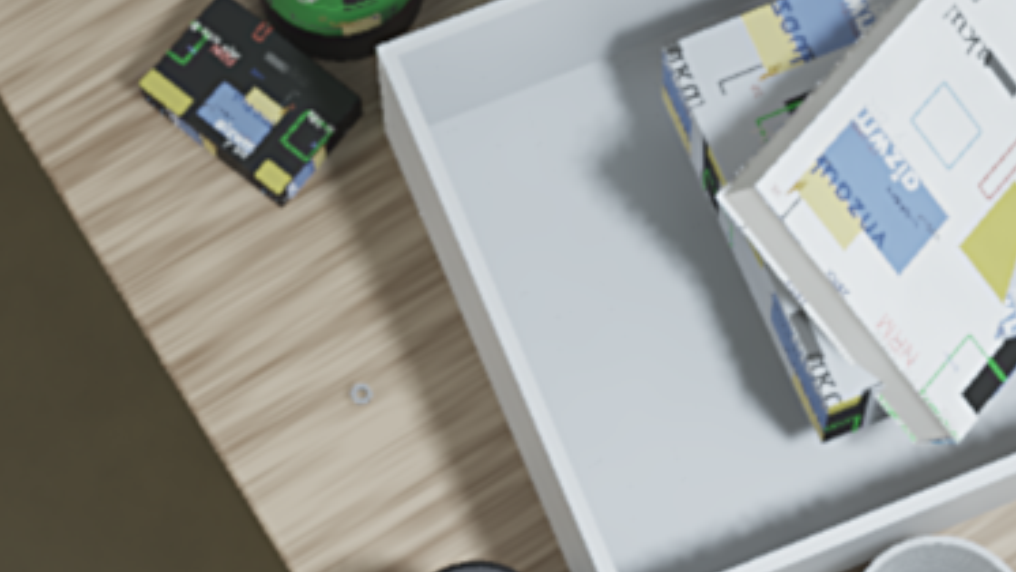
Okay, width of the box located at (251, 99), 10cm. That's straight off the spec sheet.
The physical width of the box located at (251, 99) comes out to 10cm.
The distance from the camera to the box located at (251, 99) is 137cm.
